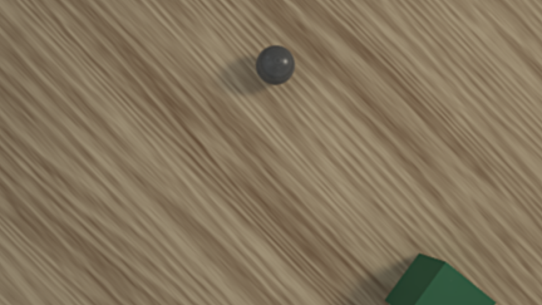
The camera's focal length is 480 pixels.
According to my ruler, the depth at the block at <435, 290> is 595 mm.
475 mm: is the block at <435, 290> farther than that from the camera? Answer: Yep
